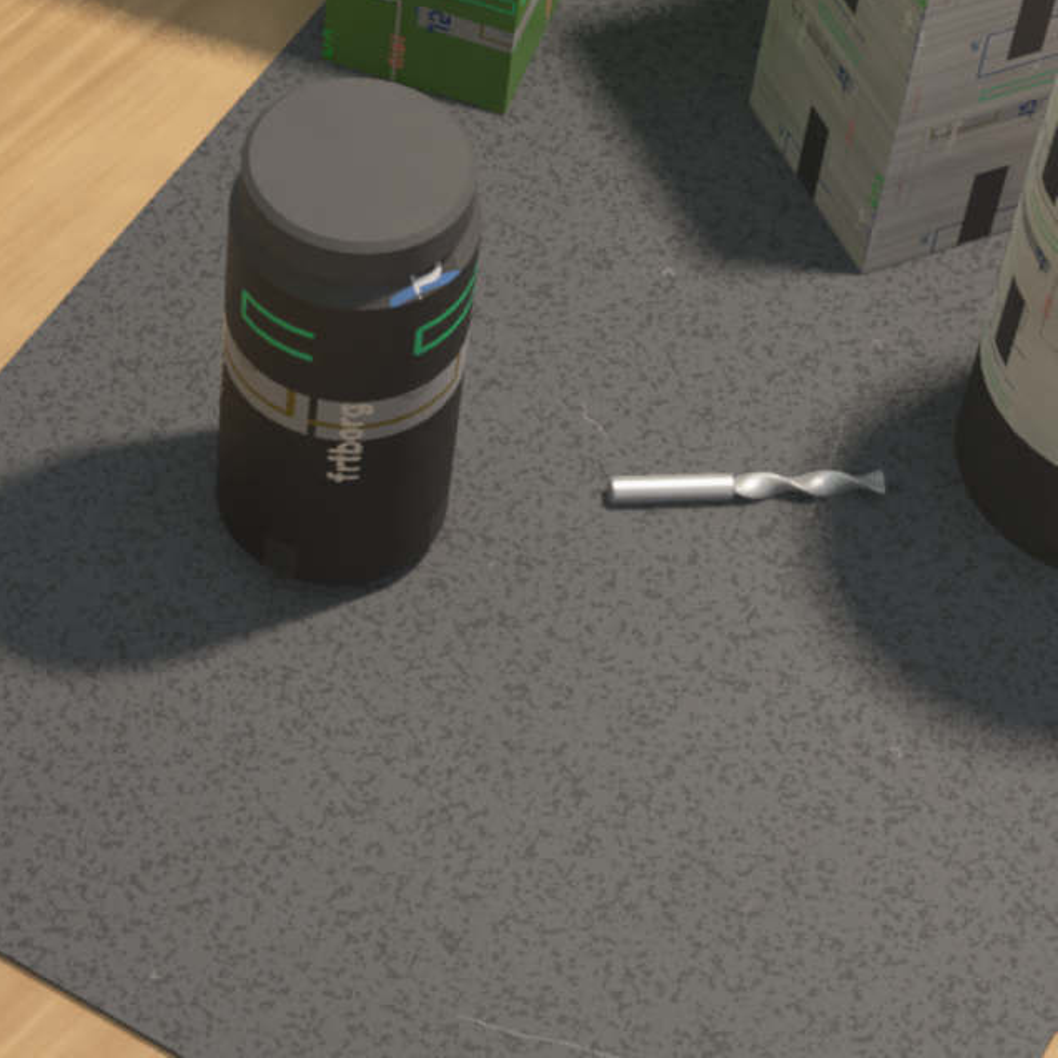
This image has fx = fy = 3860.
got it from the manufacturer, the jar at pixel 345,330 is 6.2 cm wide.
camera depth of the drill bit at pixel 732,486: 105.8 cm
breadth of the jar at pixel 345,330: 6.2 cm
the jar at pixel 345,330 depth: 95 cm
